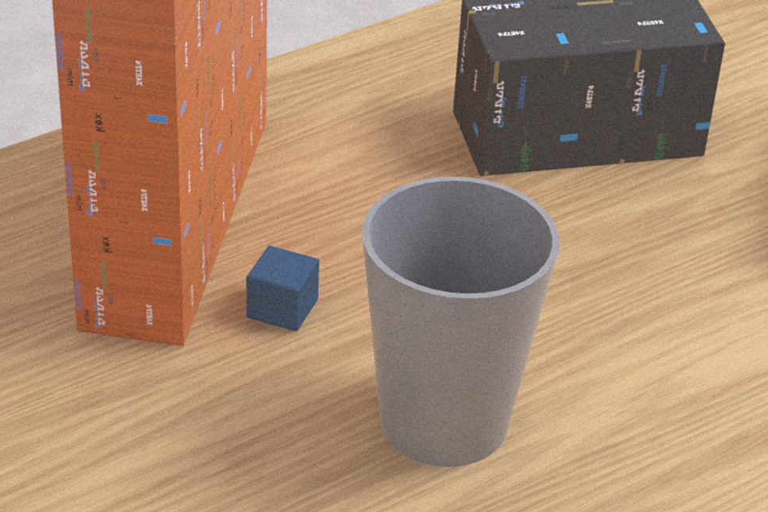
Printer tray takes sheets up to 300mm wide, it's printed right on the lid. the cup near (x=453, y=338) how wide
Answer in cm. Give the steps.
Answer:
Depth ≈ 82.2 cm
Edges: (368, 297), (531, 343)
Size in the image = √((531 − 368)² + (343 − 297)²) = 169 px
Focal length ≈ 1930 px
Physical size = depth × size in the image ÷ focal length = 82.2 × 169 ÷ 1930 = 7.2 cm
